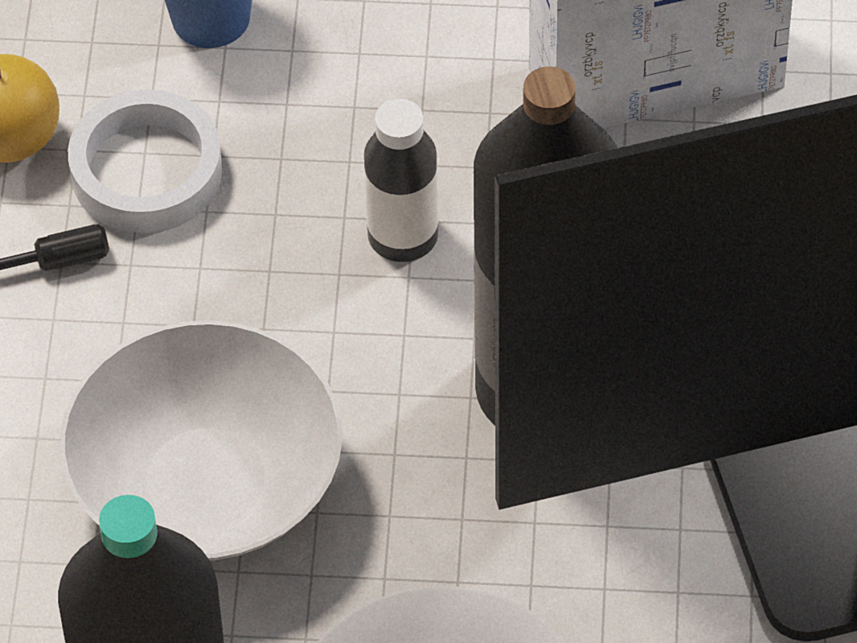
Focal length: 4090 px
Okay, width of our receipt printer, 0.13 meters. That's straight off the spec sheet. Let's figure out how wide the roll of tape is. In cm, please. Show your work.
Depth ~ 267.2 cm
Endpoints: (70, 168), (220, 154)
Span in pixels = sqrt((220 - 70)**2 + (168 - 154)**2) = 151 px
Physical span = depth * span in pixels / focal length = 267.2 * 151 / 4090 = 9.9 cm
